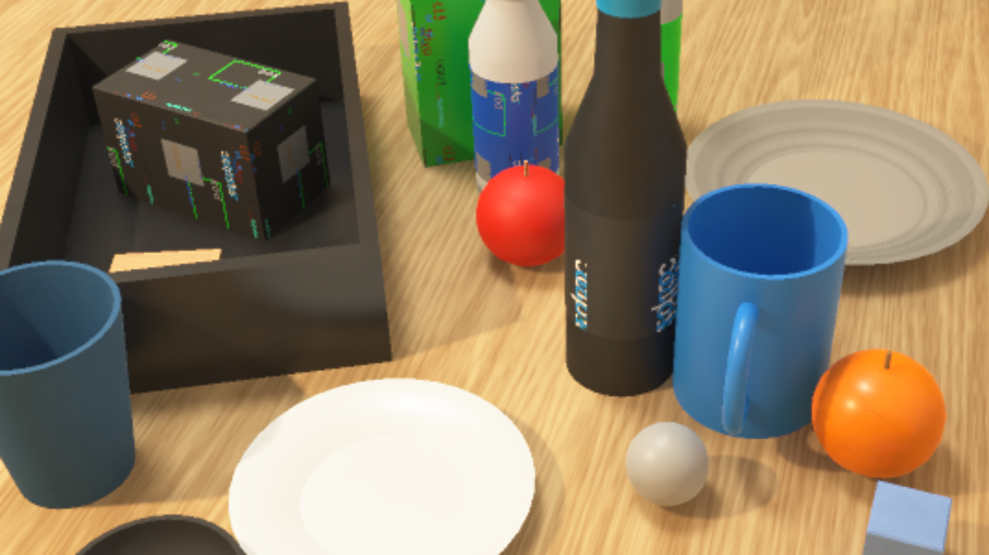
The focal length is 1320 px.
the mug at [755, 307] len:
0.13 meters.
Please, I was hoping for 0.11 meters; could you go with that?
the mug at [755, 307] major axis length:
0.13 meters.
